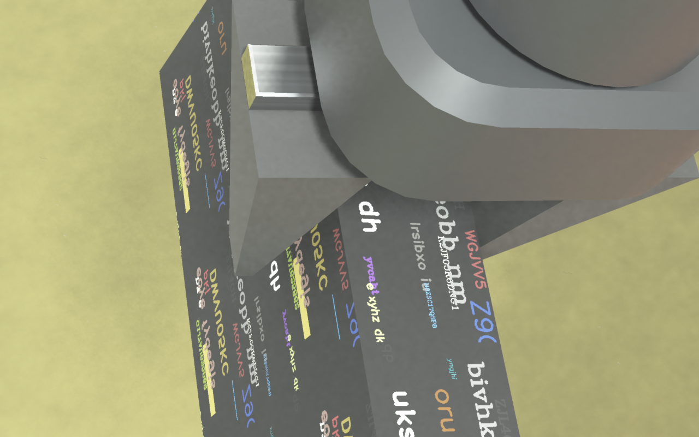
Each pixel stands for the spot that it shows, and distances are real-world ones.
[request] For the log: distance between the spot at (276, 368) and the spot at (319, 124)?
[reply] Estimated: 9.7 centimeters.
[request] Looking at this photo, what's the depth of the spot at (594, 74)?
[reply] Roughly 21.5 centimeters from the viewpoint.
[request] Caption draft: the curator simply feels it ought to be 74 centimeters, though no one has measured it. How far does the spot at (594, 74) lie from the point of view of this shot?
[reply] The spot at (594, 74) sits about 21.5 centimeters away.
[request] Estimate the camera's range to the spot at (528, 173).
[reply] Estimated at 23.7 centimeters.
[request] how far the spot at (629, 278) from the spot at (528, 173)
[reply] roughly 145.9 centimeters
